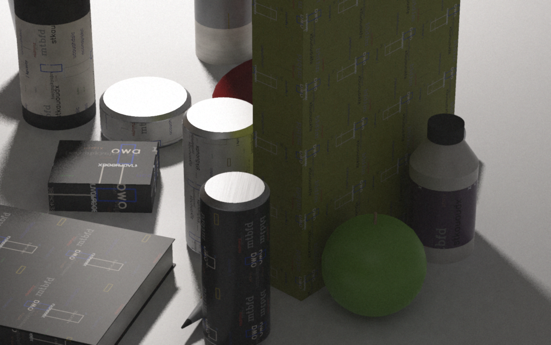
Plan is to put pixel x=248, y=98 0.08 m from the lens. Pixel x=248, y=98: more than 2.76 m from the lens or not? No
